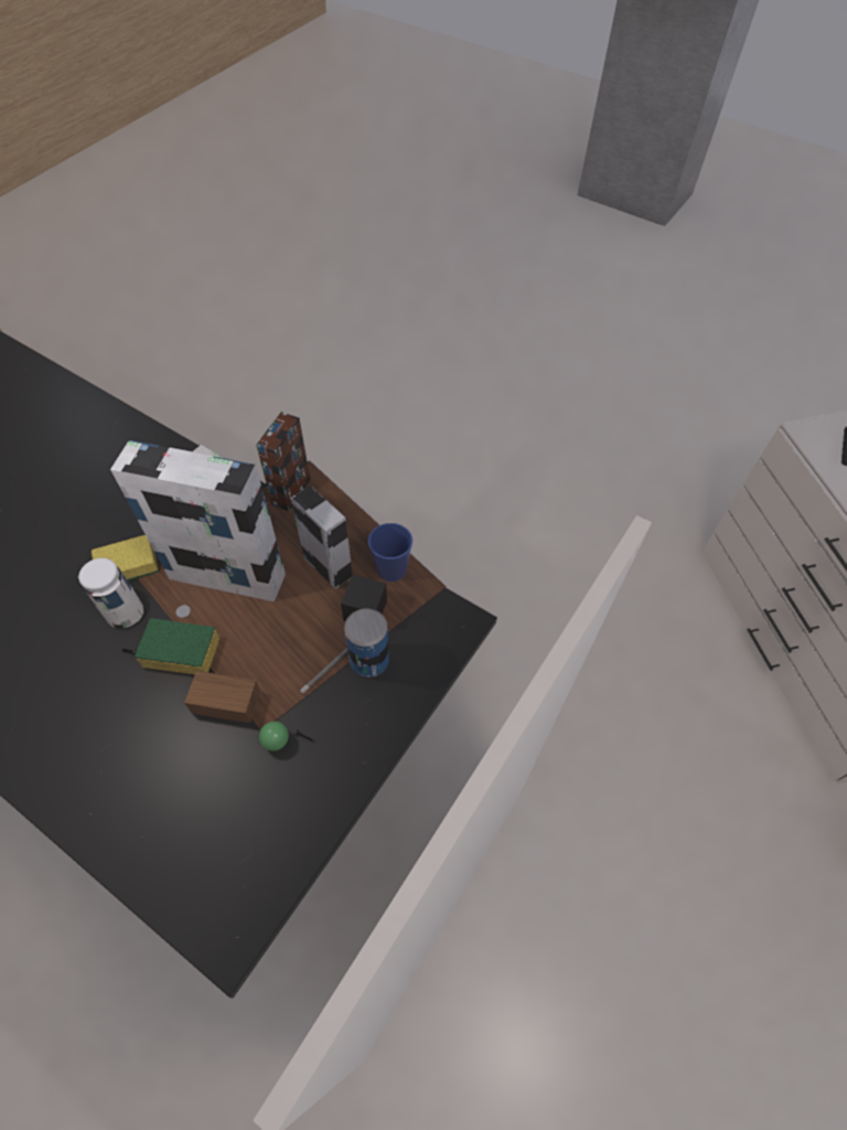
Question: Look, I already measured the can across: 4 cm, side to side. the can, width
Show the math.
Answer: Physical span ≈ 4.0 cm (as stated)
So the width is 4.0 cm.
